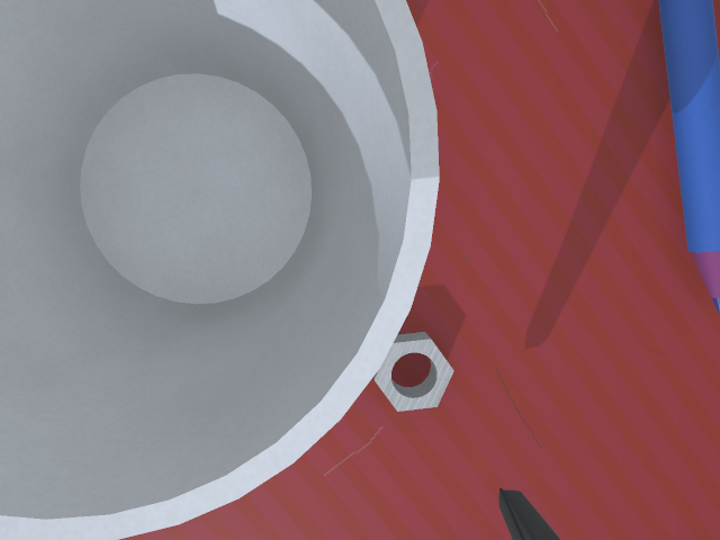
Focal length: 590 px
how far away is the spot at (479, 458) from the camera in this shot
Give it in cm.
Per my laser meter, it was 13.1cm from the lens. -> 13.1 cm
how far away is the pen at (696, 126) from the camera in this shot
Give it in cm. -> 11.8 cm
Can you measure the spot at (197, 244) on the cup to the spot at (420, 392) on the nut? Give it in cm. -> 5.5 cm
